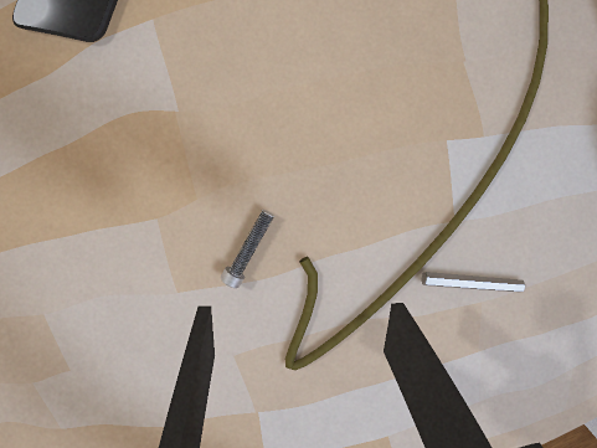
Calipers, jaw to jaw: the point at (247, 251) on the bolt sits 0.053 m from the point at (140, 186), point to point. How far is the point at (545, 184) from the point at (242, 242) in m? 0.148 m
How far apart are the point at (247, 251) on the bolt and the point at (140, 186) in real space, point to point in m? I get 0.053 m.
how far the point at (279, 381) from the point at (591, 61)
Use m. Straight line: 0.231 m.
